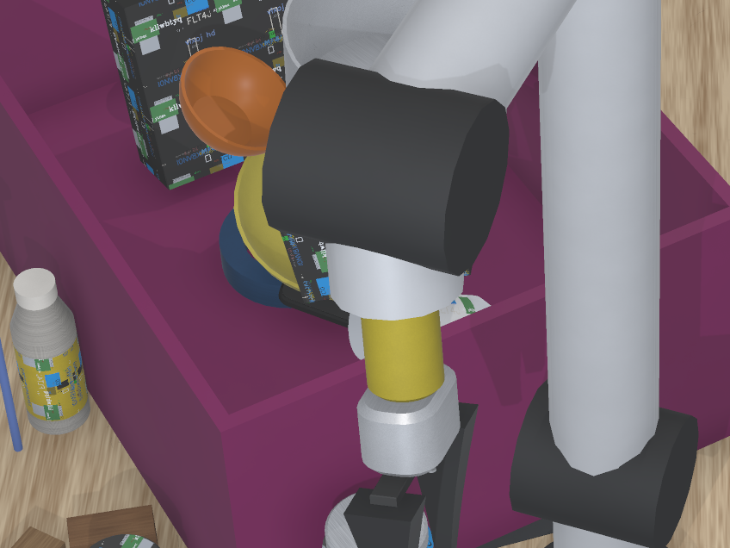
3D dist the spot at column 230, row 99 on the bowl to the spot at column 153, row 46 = 0.08 meters
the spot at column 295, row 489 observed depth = 2.05 meters
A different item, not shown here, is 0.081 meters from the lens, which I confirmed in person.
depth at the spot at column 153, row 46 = 2.38 meters
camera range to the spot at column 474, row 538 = 2.18 meters
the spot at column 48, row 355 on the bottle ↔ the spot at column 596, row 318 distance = 0.51 meters
